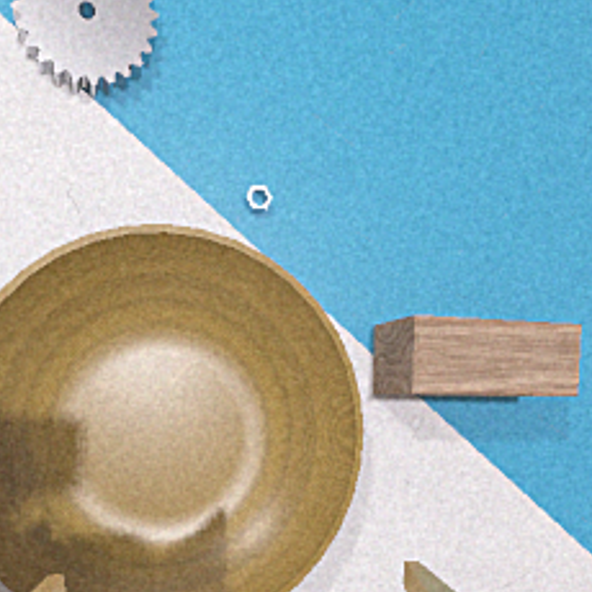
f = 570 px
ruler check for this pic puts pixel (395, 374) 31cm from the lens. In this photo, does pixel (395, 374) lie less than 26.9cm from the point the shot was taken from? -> No.
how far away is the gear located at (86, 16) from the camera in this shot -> 31.3cm from the camera.
